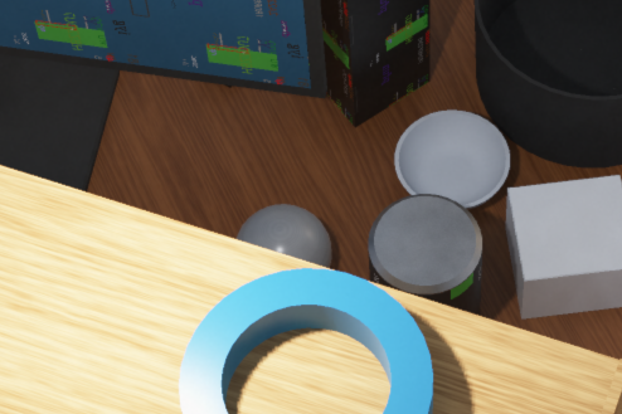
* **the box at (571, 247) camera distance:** 150 cm
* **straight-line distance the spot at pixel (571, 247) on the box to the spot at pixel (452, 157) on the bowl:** 14 cm
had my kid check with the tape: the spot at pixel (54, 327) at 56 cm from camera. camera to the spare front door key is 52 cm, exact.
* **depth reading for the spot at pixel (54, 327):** 56 cm
